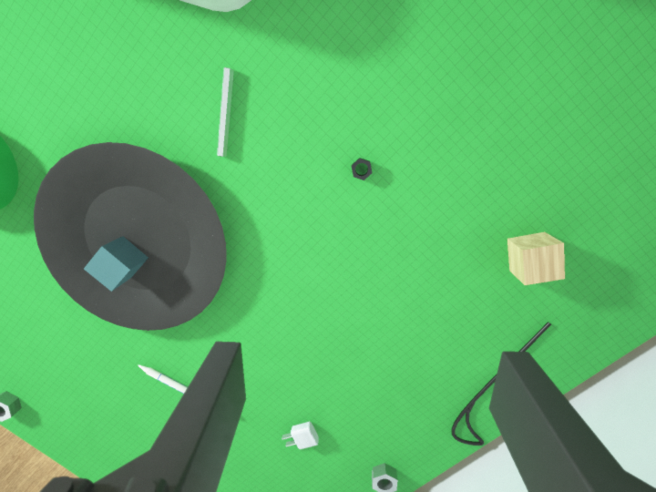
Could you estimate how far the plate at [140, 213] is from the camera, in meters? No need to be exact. about 0.4 m
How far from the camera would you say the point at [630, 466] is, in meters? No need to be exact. about 0.36 m
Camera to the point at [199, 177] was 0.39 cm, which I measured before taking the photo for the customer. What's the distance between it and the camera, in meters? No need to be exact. 0.39 cm can't be right. It looks like about 0.39 m.
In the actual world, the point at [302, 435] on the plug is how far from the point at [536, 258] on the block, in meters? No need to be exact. about 0.35 m
